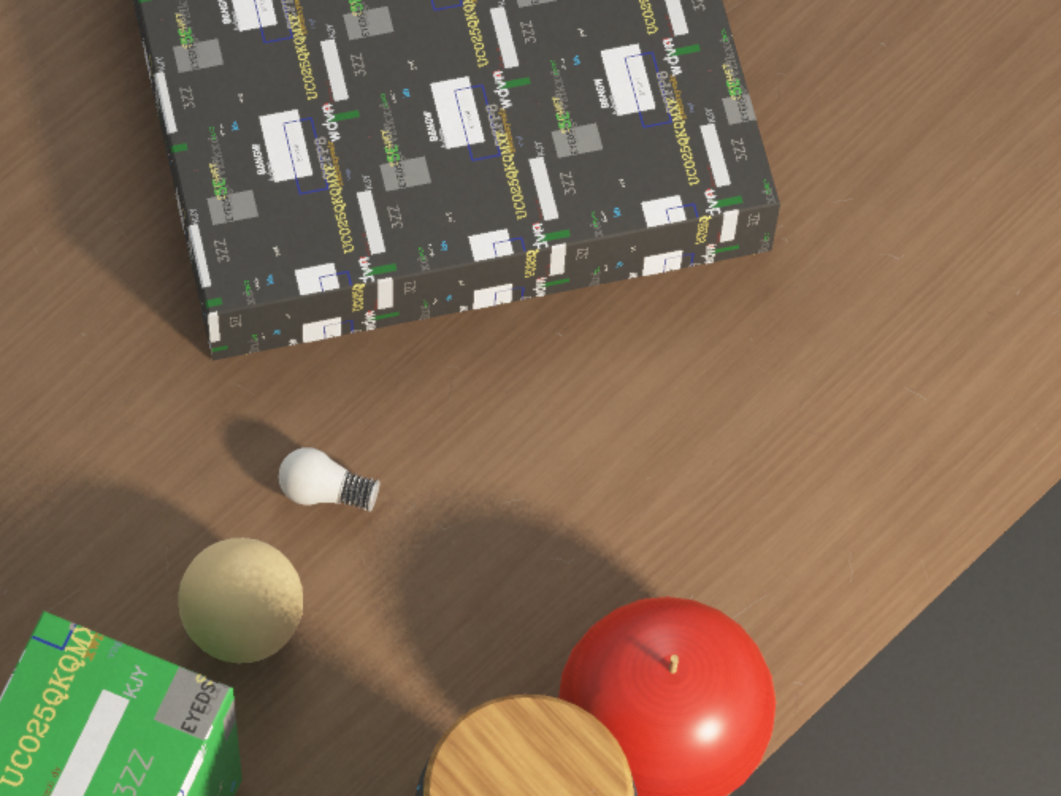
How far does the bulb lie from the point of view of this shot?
1.42 m
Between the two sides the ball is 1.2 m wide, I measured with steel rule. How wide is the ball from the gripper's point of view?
About 0.04 m, going by the photo. Is 1.2 m a typo?
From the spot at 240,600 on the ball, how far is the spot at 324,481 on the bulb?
0.07 m
